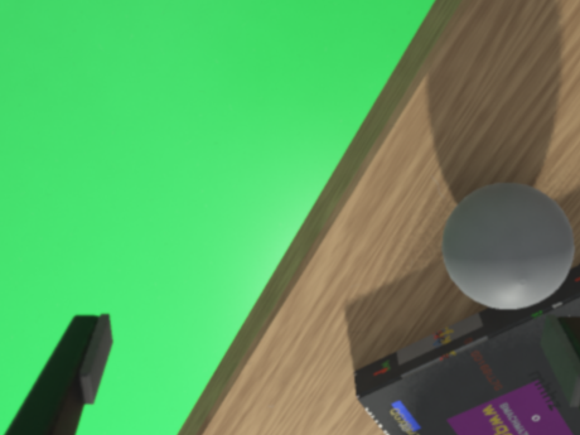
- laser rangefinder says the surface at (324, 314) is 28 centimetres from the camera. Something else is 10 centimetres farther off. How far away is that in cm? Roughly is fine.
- 38 centimetres
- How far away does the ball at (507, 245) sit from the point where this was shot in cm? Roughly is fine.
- 22 centimetres
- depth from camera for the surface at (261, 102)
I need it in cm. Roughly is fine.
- 94 centimetres
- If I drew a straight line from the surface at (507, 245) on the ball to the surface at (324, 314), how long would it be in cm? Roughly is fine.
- 8 centimetres
